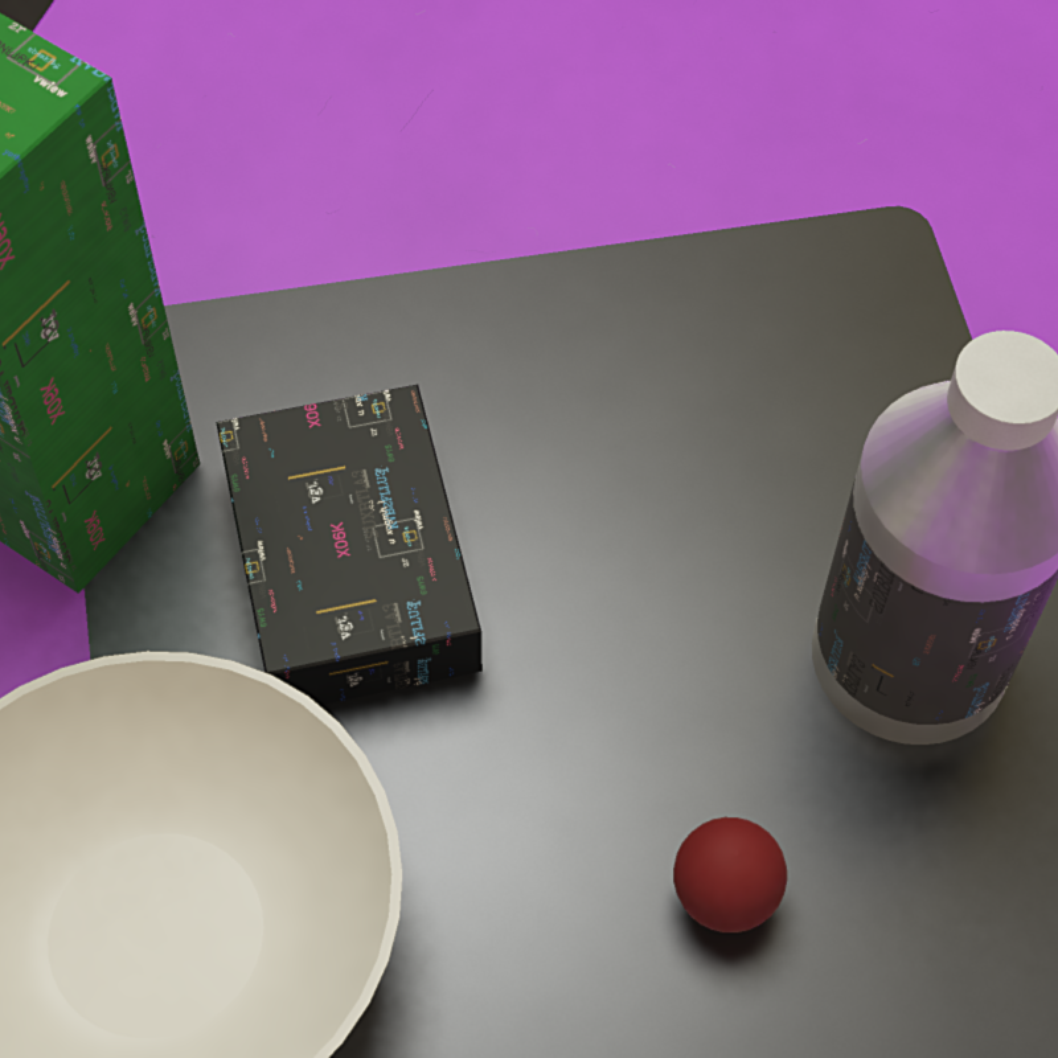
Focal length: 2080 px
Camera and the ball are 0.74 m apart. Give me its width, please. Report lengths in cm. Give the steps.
Depth = 74.0 cm, as given
Opposite edges: (673, 874), (786, 874)
Span in the image = 786 − 673 = 113 px
True span = depth × span in the image ÷ focal length = 74.0 × 113 ÷ 2080 = 4.0 cm
